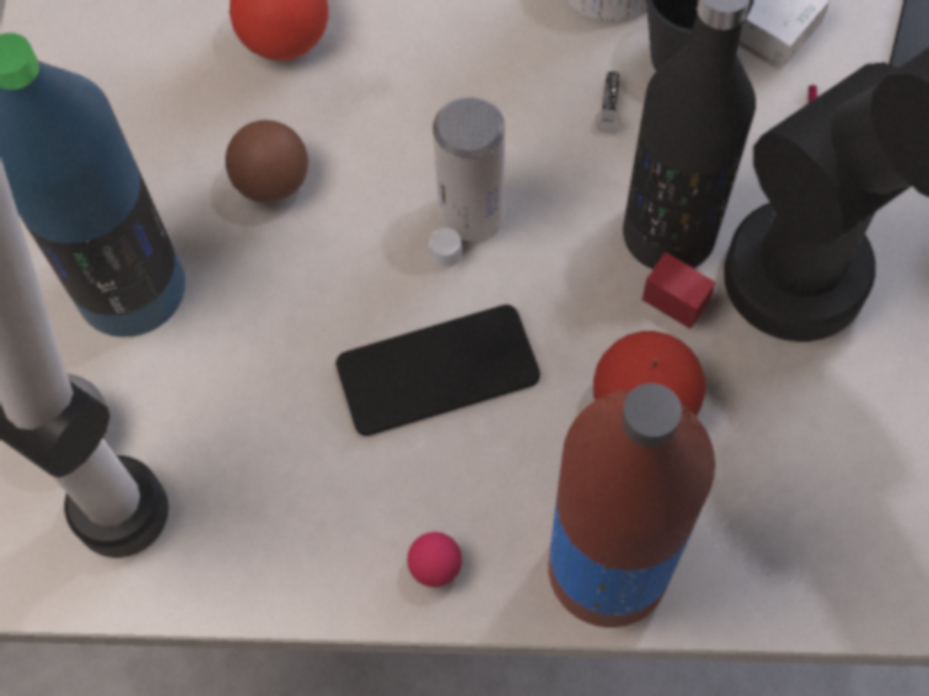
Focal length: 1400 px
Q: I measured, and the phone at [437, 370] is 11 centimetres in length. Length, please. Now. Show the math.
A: True size = 11.0 cm (given)
No estimate is needed, so the answer is 11.0 cm.
